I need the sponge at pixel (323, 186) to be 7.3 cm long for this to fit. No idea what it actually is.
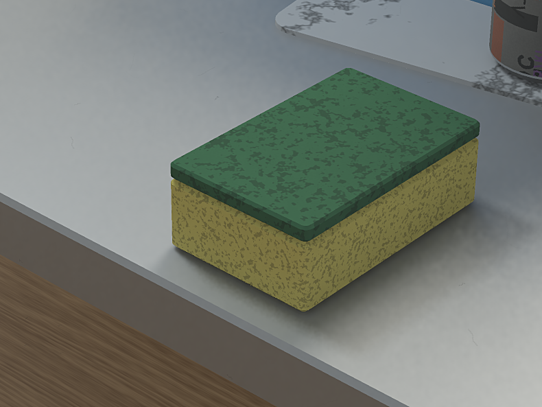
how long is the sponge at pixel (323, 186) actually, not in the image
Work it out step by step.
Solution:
Depth ~ 63.5 cm
Opposite edges: (199, 257), (464, 114)
Span in pixels = sqrt((464 - 199)**2 + (257 - 114)**2) = 301 px
Focal length ~ 1840 px
Physical span = depth * span in pixels / focal length = 63.5 * 301 / 1840 = 10.4 cm
